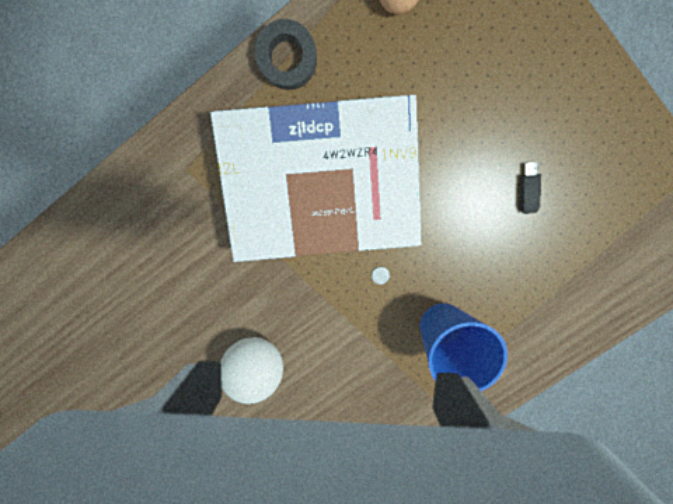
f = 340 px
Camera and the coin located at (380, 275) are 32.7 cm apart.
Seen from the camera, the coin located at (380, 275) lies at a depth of 32.7 cm.
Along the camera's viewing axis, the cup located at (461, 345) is 33.1 cm out.
